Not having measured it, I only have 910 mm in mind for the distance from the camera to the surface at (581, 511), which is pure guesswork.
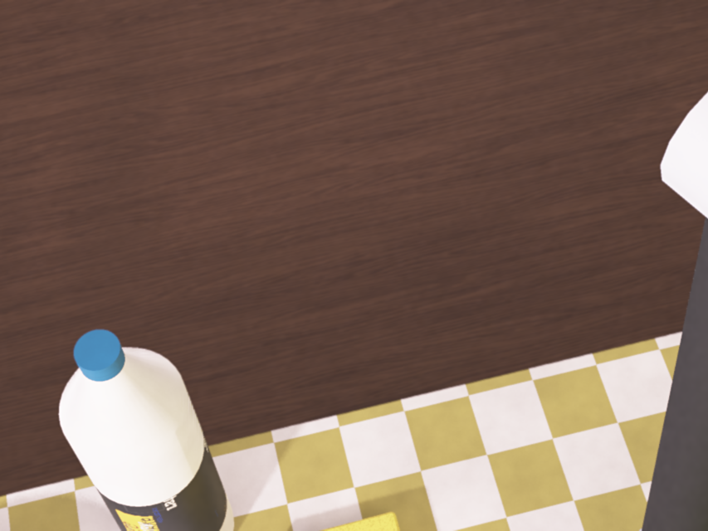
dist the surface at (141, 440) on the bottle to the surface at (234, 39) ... 1392 mm
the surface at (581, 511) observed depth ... 1132 mm
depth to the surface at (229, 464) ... 1176 mm
